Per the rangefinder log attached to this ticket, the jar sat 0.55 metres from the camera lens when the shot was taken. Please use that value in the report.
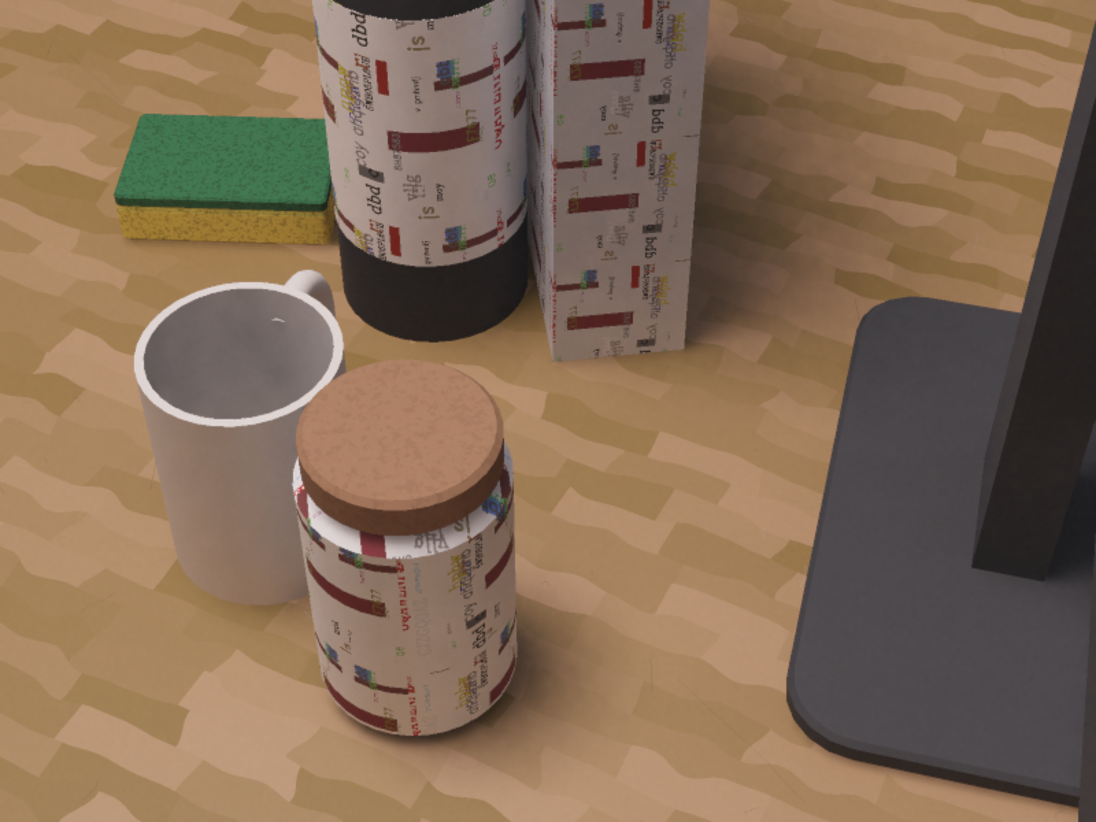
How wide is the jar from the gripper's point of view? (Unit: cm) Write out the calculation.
Distance ≈ 55.0 cm (from the question)
Edges: (303, 550), (514, 544)
Span in pixels = √((514 - 303)² + (550 - 544)²) = 211 px
Focal length ≈ 1820 px
Actual span = distance · span in pixels / focal length = 55.0 · 211 / 1820 = 6.4 cm
